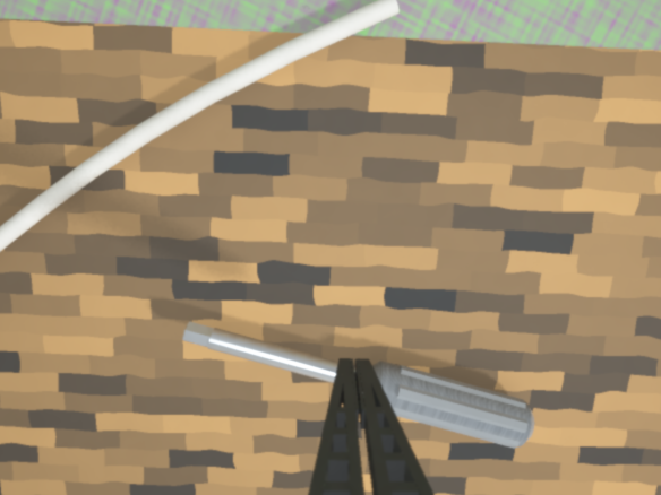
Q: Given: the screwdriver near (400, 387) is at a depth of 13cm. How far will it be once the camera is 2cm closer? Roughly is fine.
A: 11cm
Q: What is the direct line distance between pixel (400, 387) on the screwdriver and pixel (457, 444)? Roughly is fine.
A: 4cm
